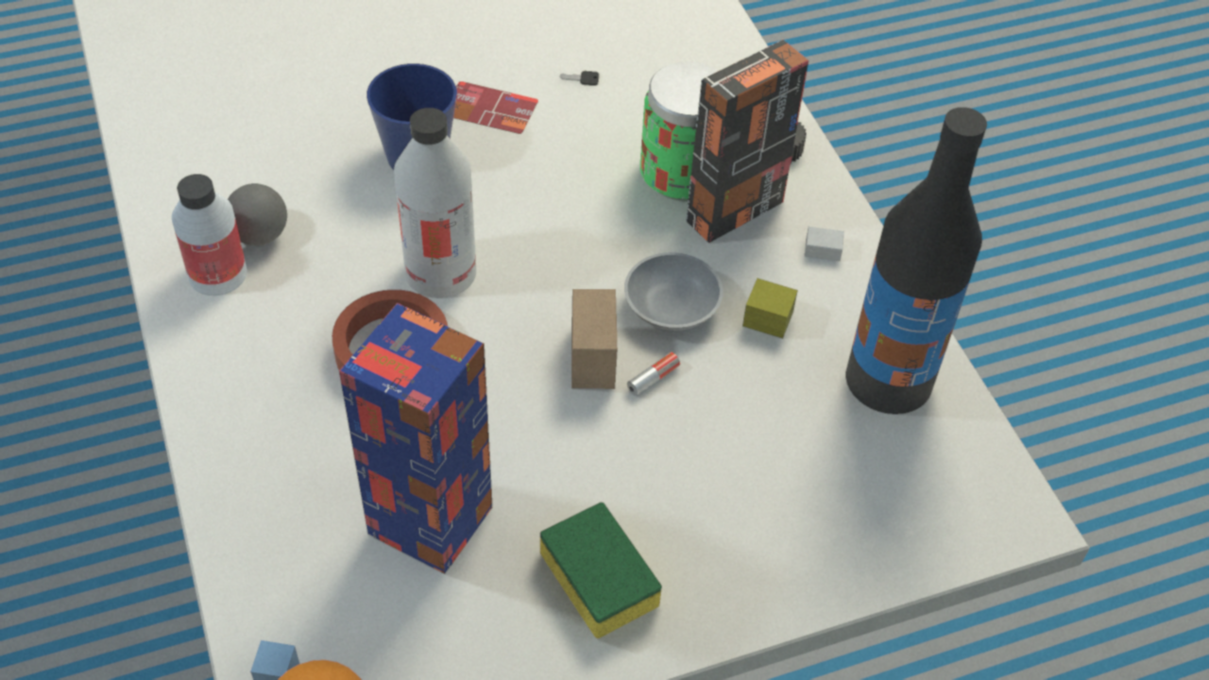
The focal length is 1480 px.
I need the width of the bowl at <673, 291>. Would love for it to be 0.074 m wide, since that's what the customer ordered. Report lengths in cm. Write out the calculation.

Distance from the camera ≈ 132.0 cm
Edge pixels: (624, 291), (722, 291)
Size in the image = 722 − 624 = 98 px
Real size = distance from the camera × size in the image ÷ focal length = 132.0 × 98 ÷ 1480 = 8.7 cm
